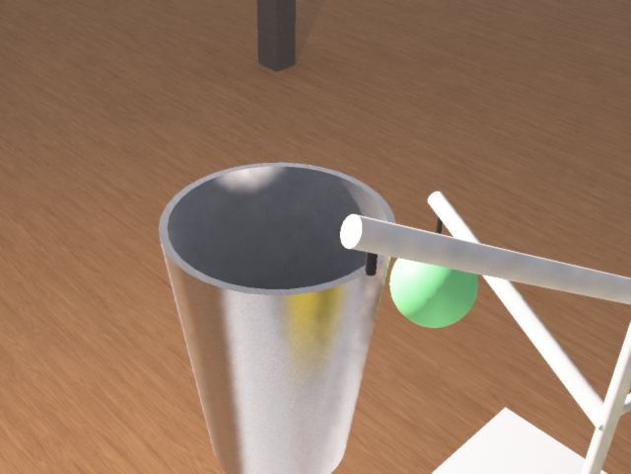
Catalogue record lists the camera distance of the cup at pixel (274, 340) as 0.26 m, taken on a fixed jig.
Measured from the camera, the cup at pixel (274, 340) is 0.26 m away.
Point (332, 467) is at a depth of 0.33 m.
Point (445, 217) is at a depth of 0.47 m.
